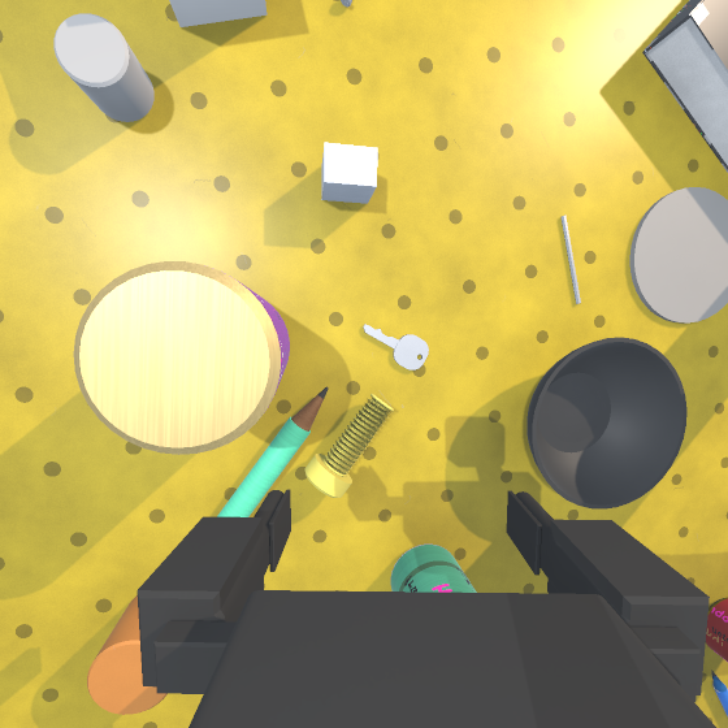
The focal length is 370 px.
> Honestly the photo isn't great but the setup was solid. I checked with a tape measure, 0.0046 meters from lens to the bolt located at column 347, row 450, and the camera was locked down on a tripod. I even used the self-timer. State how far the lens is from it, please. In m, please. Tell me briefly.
It looks closer to 0.242 meters, so I'd double-check that 0.0046 meters.
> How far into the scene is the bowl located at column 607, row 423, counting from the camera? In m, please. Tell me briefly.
That's 0.293 meters.
